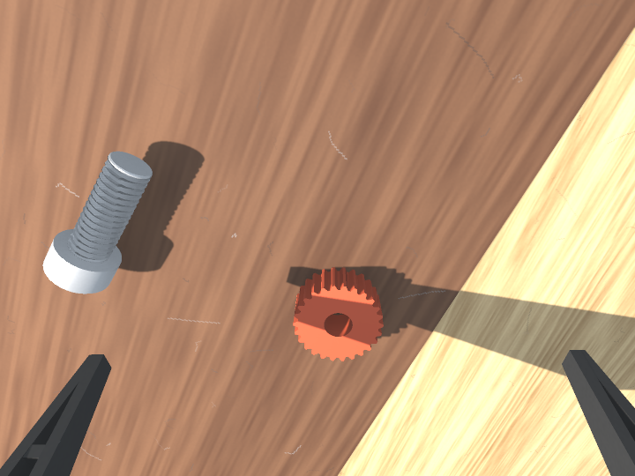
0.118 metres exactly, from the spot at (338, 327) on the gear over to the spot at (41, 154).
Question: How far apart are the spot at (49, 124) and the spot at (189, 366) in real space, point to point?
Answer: ~0.104 metres

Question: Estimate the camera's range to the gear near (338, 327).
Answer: ~0.161 metres

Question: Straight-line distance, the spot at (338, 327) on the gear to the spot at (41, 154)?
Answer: 0.118 metres

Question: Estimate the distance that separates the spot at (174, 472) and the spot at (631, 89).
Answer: ~0.239 metres

